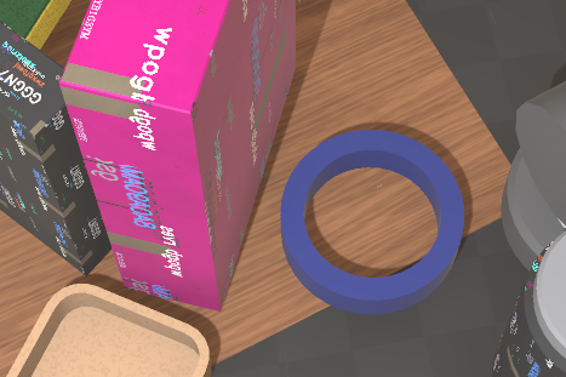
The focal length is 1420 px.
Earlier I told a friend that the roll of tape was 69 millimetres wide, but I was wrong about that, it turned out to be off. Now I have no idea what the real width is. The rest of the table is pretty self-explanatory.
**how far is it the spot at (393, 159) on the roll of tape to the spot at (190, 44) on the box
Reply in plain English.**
Straight-line distance, the spot at (393, 159) on the roll of tape to the spot at (190, 44) on the box: 254 millimetres.

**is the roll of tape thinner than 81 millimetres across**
no

